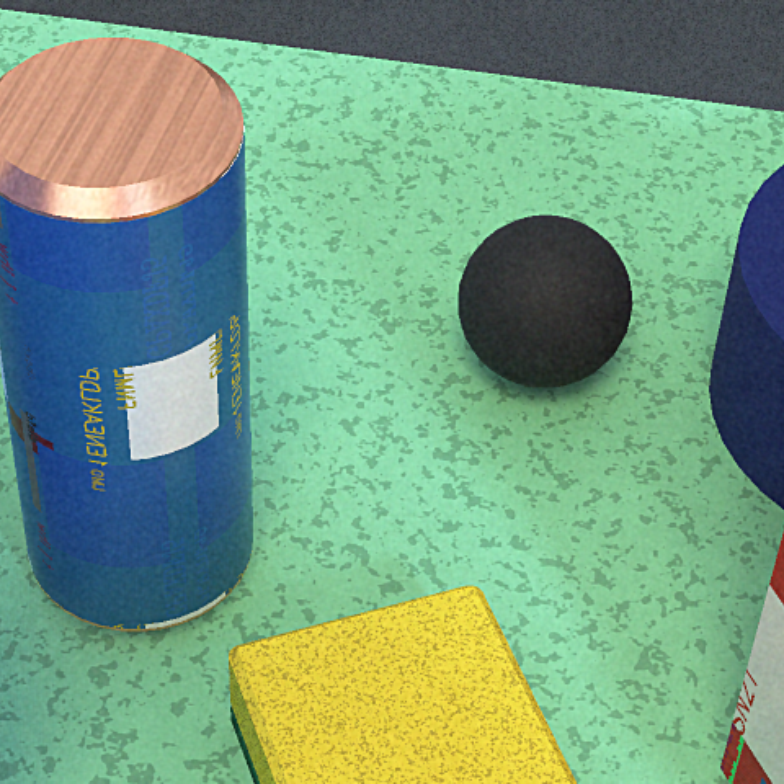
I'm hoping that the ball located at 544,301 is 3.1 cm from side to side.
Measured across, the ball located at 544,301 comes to 4.2 cm.
